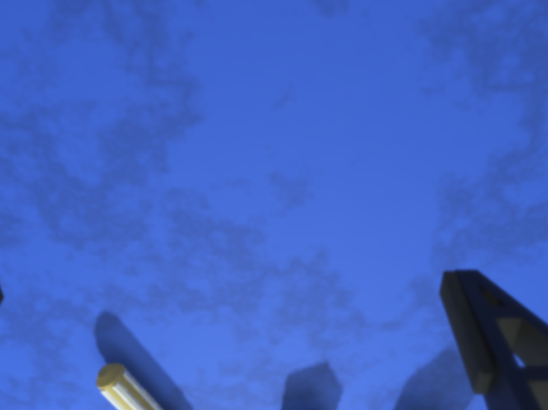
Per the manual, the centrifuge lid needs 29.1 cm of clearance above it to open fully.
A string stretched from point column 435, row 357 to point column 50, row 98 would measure 18.1 cm.
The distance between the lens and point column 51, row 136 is 18.8 cm.
